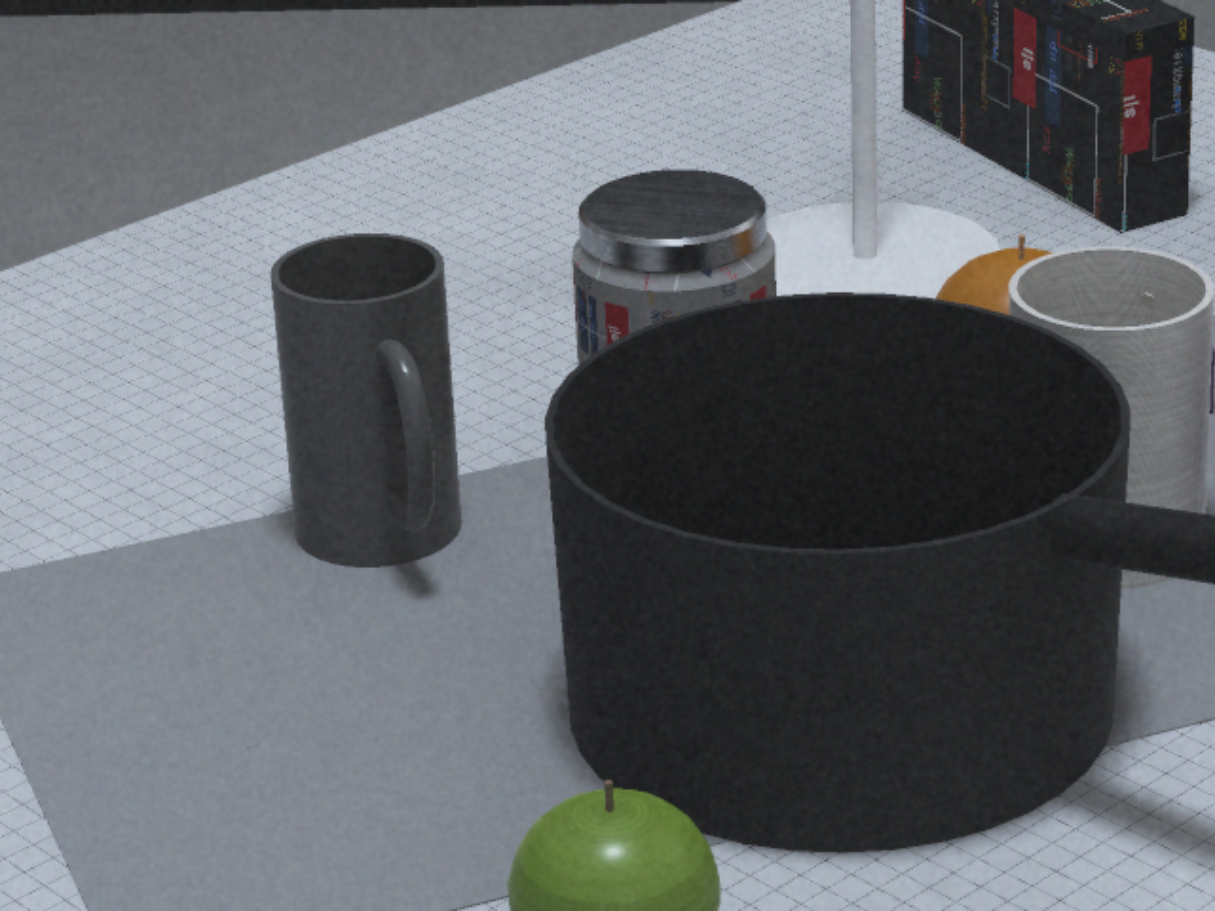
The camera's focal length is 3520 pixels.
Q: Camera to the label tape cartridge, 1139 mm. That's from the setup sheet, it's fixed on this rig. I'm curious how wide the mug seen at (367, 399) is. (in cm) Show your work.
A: Distance ~ 134.7 cm
Edge pixels: (283, 407), (452, 393)
Size in pixels = sqrt((452 - 283)**2 + (407 - 393)**2) = 170 px
Physical size = distance * size in pixels / focal length = 134.7 * 170 / 3520 = 6.5 cm
